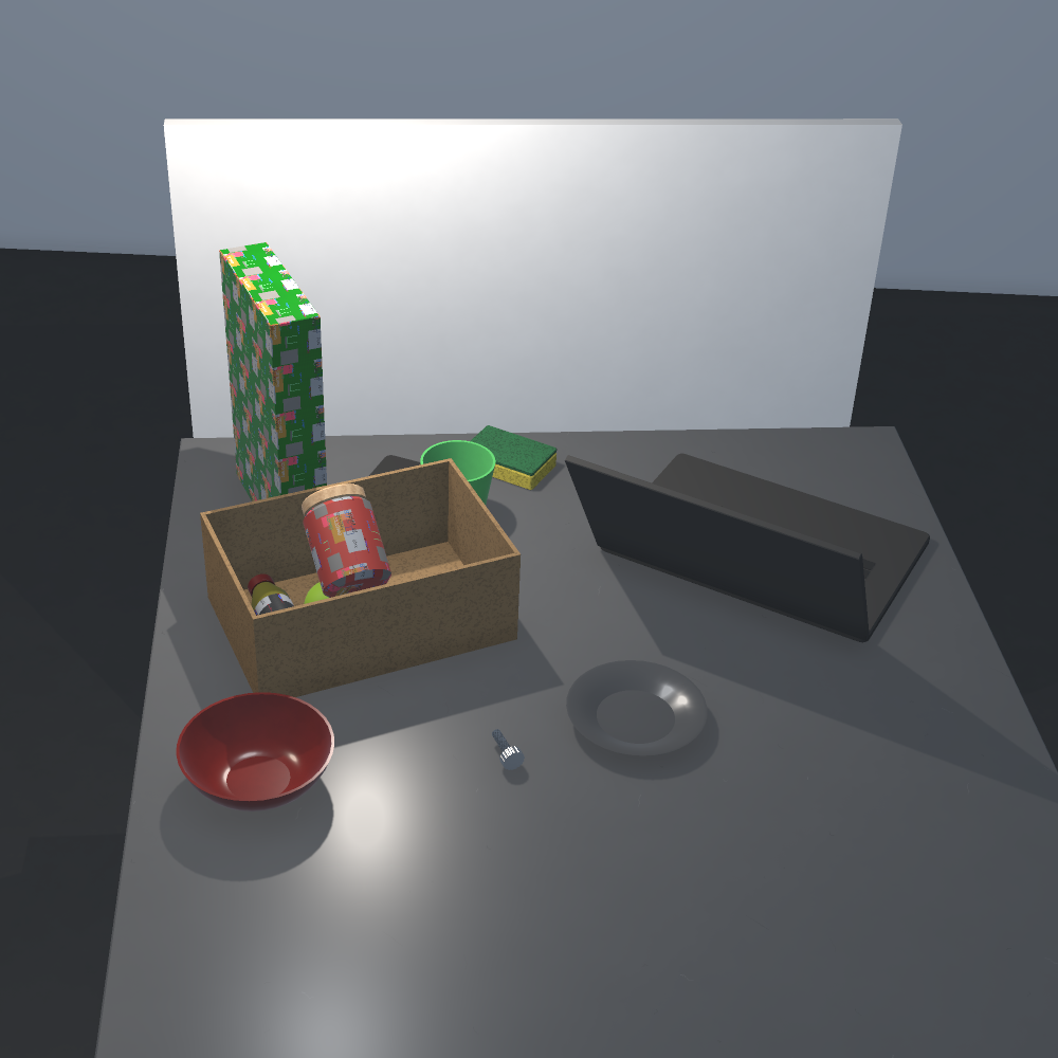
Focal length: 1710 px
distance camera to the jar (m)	1.83
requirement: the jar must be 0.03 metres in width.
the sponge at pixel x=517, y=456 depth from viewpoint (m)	2.18
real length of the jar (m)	0.12
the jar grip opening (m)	0.08
